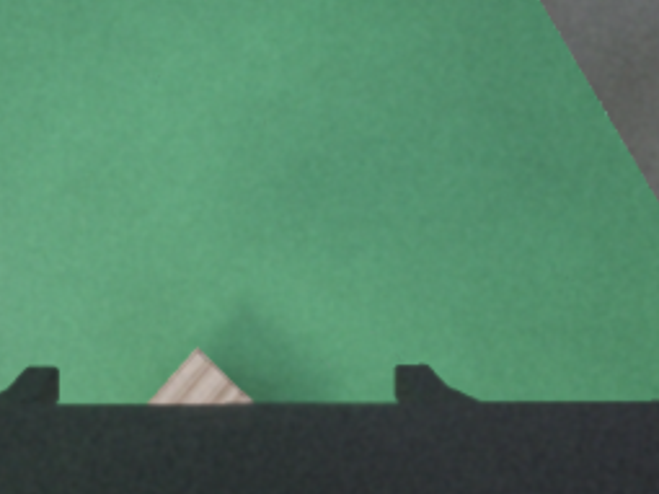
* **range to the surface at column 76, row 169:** 26.8 cm
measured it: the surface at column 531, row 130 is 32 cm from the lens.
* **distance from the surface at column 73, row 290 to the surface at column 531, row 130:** 23.2 cm
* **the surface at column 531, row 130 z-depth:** 32 cm
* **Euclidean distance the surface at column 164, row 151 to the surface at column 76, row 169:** 4.2 cm
